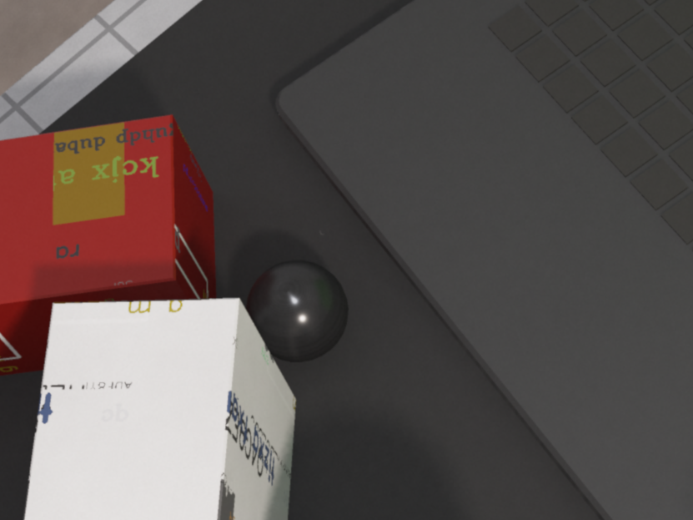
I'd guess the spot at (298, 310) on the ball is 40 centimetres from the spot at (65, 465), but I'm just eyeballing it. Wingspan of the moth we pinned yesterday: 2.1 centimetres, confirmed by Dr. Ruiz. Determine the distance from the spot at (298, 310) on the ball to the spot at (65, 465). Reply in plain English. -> approx 12 centimetres
